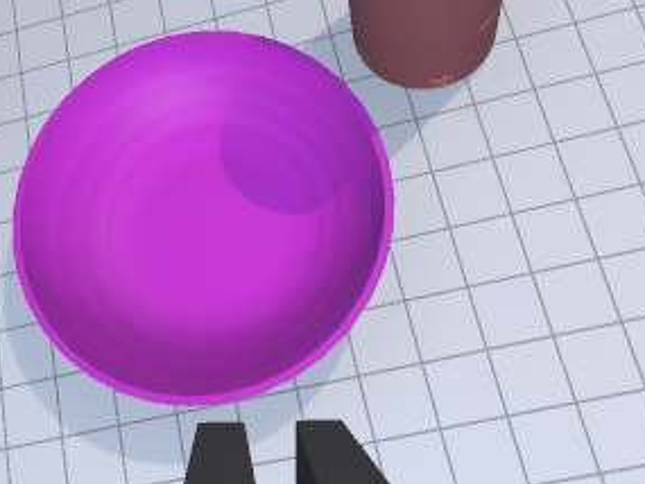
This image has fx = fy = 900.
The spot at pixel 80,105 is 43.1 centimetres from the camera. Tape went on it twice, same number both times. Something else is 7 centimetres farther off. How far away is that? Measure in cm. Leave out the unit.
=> 50.1
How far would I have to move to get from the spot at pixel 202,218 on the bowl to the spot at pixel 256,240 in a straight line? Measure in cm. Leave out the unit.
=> 3
